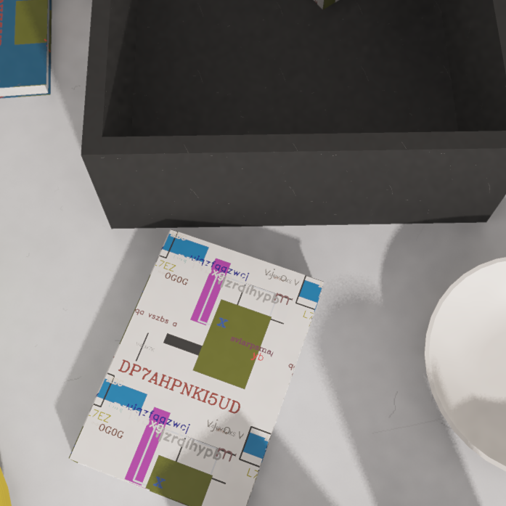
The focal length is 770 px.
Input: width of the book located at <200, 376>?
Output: About 12 centimeters
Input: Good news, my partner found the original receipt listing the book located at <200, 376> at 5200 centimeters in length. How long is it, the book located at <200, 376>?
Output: 5200 centimeters can't be right. It looks like about 18 centimeters.
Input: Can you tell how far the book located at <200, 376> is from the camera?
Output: About 54 centimeters
